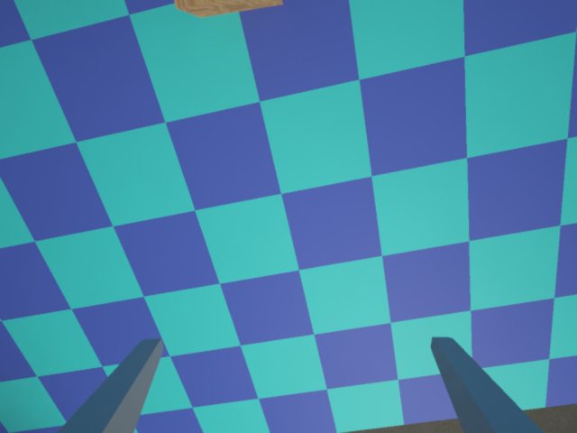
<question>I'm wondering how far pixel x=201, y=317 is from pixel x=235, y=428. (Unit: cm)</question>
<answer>Roughly 10.2 centimeters.</answer>
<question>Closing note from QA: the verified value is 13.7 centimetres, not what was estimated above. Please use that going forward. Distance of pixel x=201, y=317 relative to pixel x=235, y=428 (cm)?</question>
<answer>13.7 centimeters.</answer>
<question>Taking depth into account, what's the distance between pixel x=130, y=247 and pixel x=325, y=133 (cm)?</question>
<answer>Roughly 17.4 centimeters.</answer>
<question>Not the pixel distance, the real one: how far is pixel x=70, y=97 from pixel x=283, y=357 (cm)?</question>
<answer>Roughly 26.3 centimeters.</answer>
